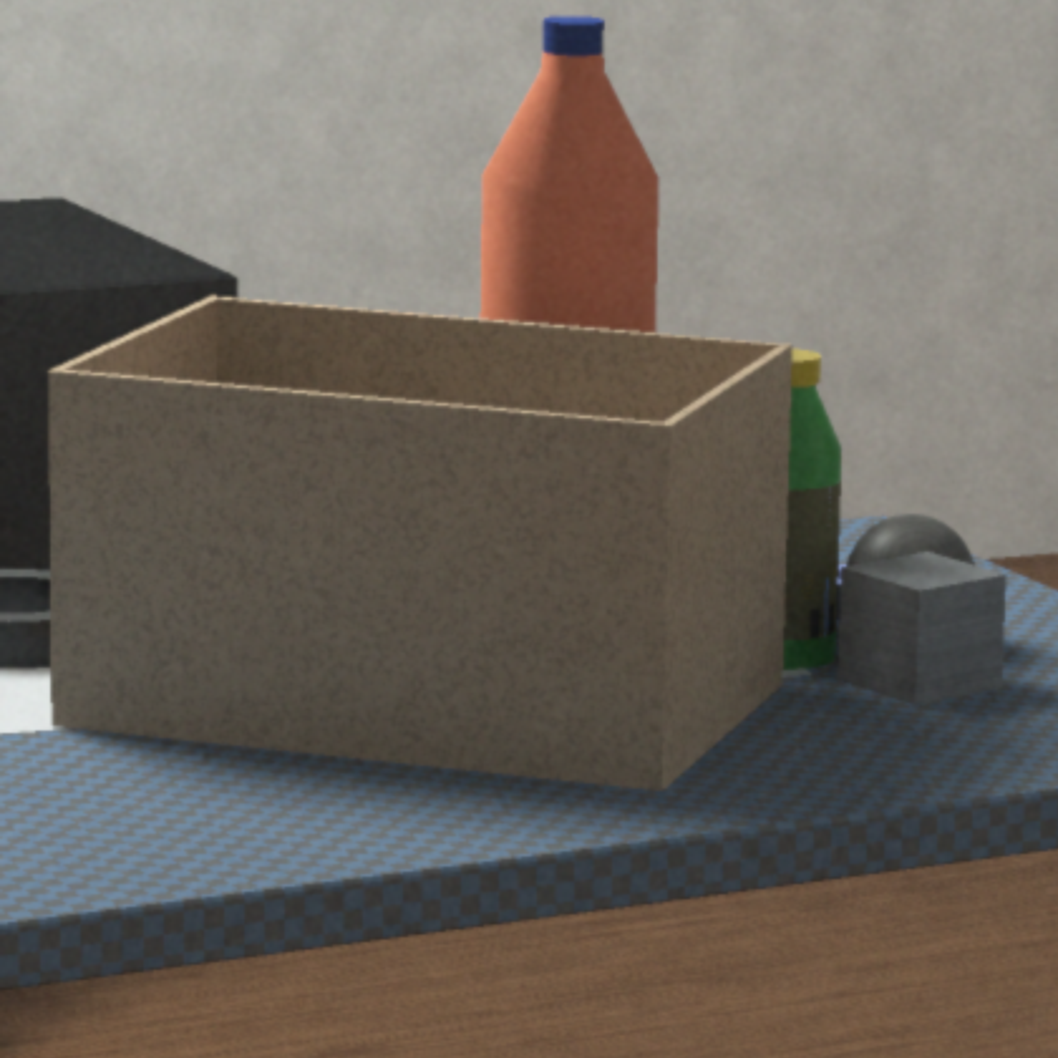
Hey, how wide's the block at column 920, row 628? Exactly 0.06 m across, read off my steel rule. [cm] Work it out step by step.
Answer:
Real size = 6.0 cm, as given
No estimate is needed, so the answer is 6.0 cm.
